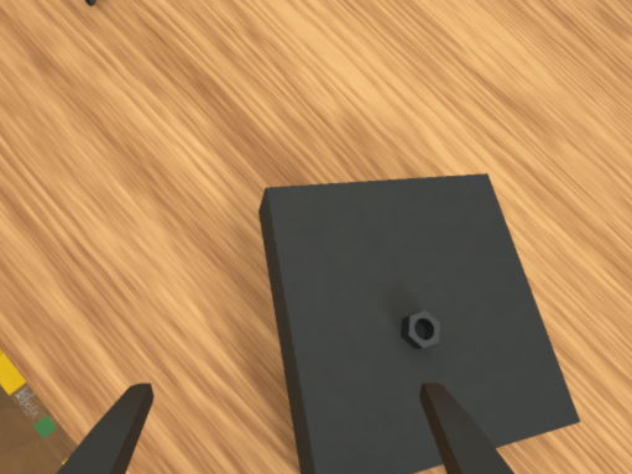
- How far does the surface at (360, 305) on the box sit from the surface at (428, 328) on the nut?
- approximately 4.3 centimetres
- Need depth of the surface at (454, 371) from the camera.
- approximately 22.1 centimetres
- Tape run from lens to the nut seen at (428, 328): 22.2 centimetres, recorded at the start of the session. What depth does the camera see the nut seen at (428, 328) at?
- 22.2 centimetres
